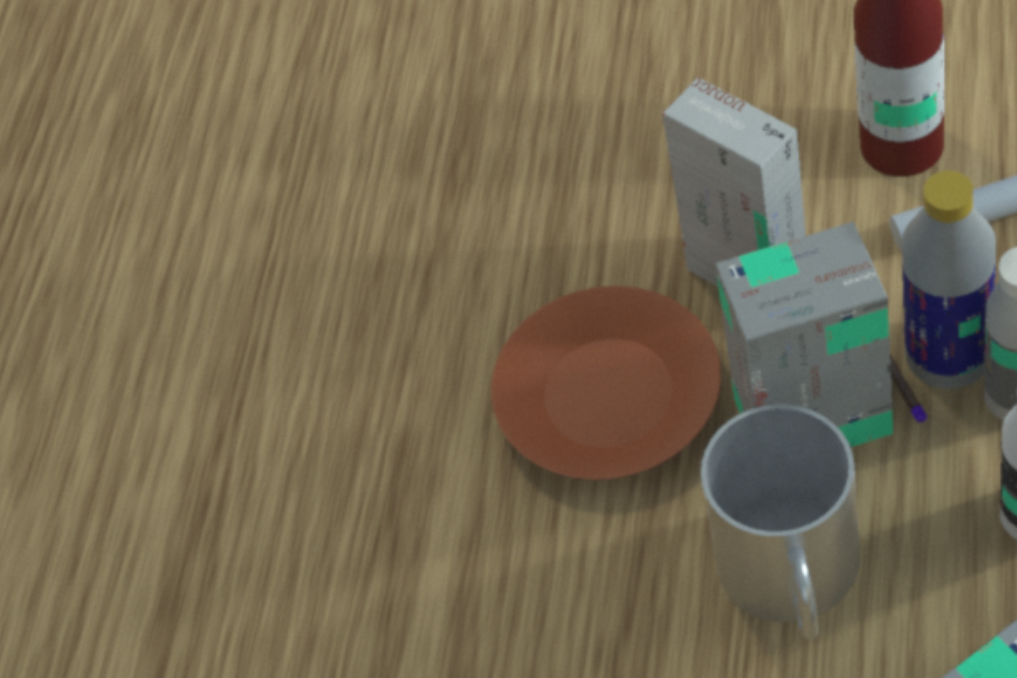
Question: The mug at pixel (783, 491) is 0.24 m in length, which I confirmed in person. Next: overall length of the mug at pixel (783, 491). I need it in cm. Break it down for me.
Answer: Real size: about 24.0 cm (as stated)
There's nothing to calculate: the length is 24.0 cm.
